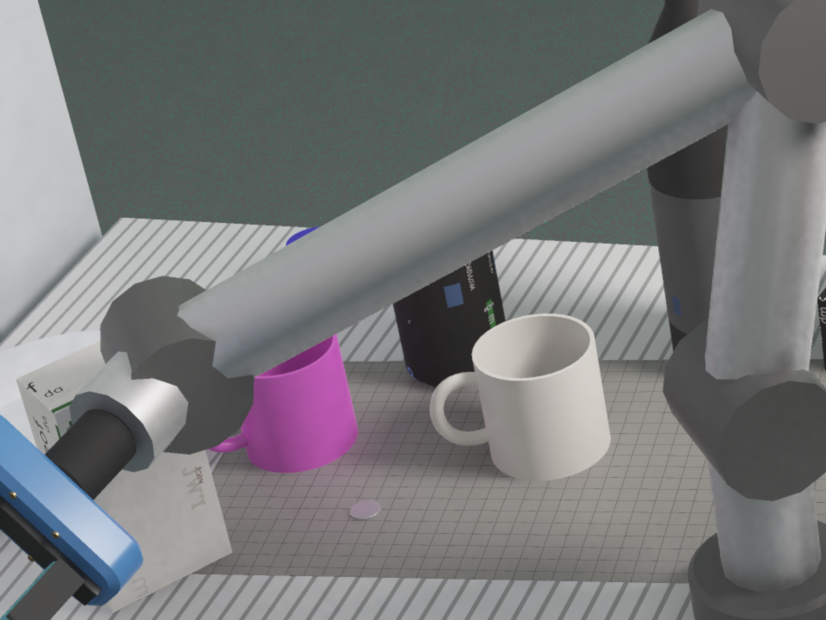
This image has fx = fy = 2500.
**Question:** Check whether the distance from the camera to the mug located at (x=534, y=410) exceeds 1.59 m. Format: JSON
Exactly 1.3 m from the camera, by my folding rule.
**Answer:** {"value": false}

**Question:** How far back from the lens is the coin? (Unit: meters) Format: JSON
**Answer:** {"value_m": 1.32}

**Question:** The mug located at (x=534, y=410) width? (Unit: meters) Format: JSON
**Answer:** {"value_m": 0.09}

